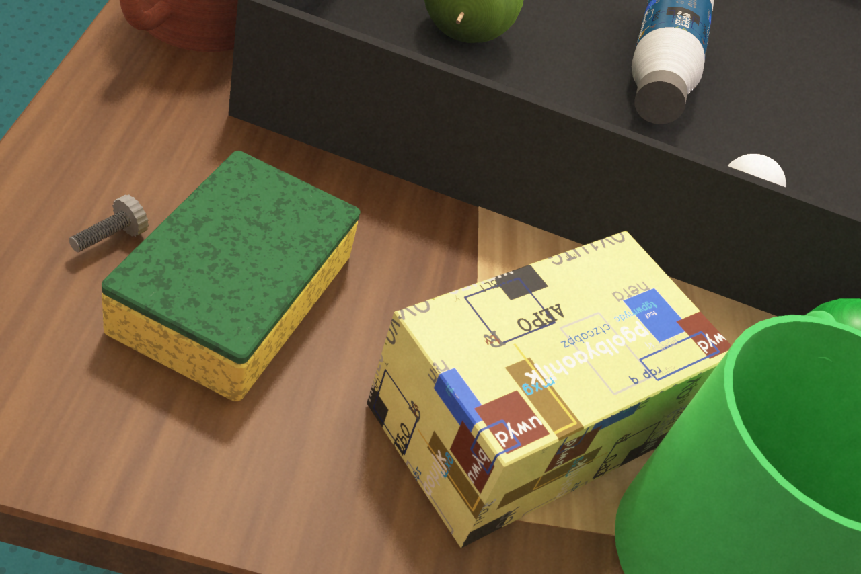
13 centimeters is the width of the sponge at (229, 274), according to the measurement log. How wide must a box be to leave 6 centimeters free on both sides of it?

25 centimeters

